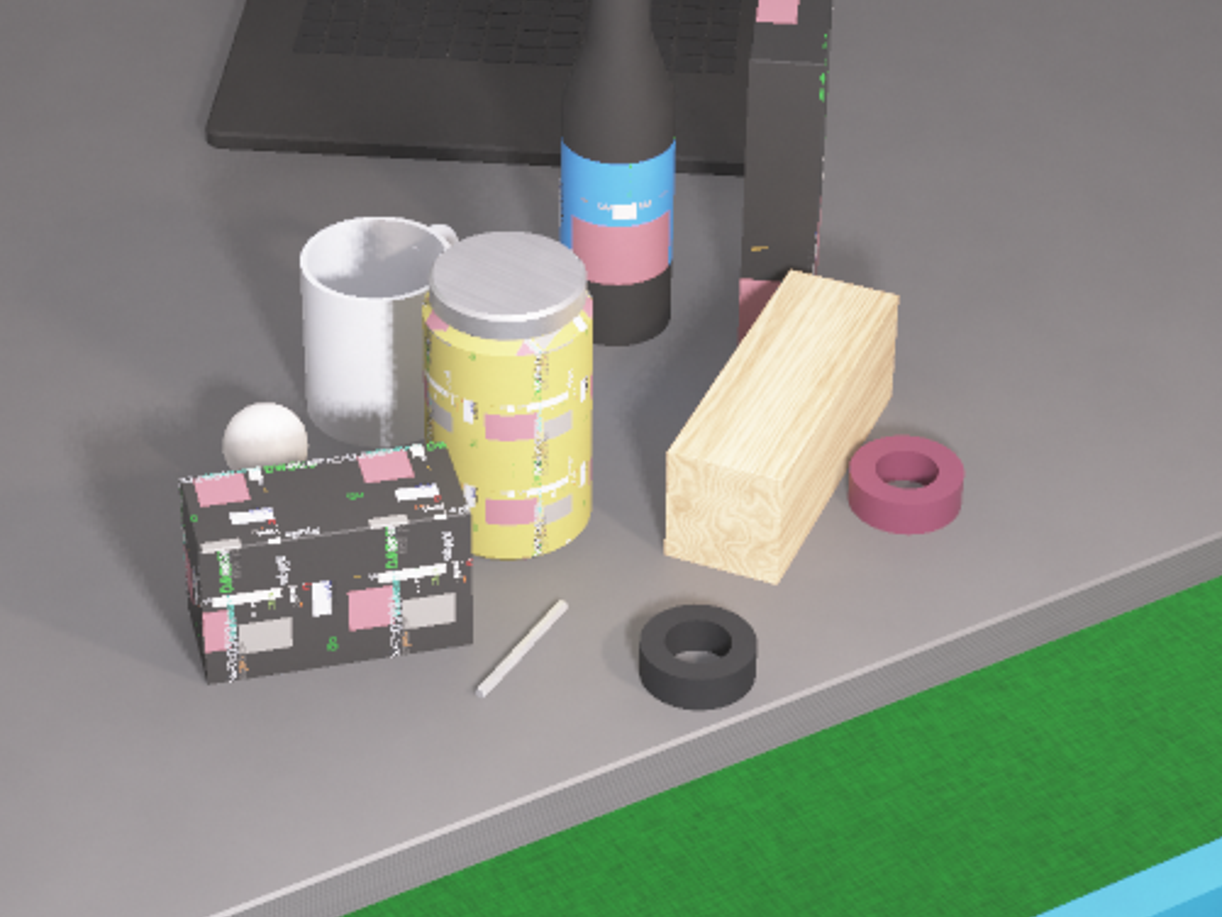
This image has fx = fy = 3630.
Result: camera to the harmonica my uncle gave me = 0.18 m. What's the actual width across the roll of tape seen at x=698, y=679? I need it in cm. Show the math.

Depth: about 170.8 cm
Opposite edges: (640, 657), (754, 657)
Span in the image = 754 - 640 = 114 px
True span = depth * span in the image / focal length = 170.8 * 114 / 3630 = 5.4 cm
